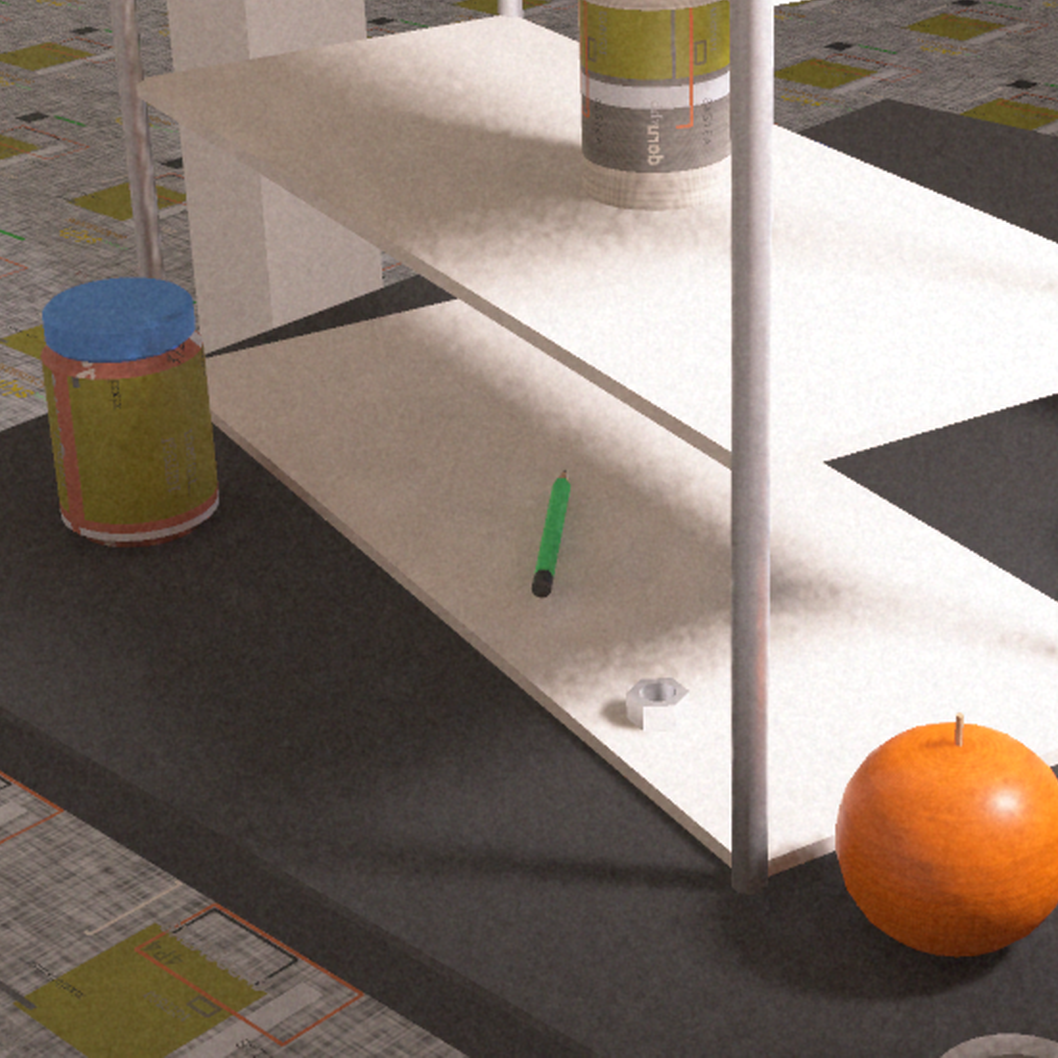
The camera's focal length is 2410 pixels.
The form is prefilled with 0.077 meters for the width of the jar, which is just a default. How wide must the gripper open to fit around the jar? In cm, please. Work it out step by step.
Distance from the camera ≈ 97.2 cm
Edges: (50, 422), (209, 402)
Apparent size = √((209 − 50)² + (422 − 402)²) = 160 px
True size = distance from the camera × apparent size ÷ focal length = 97.2 × 160 ÷ 2410 = 6.5 cm
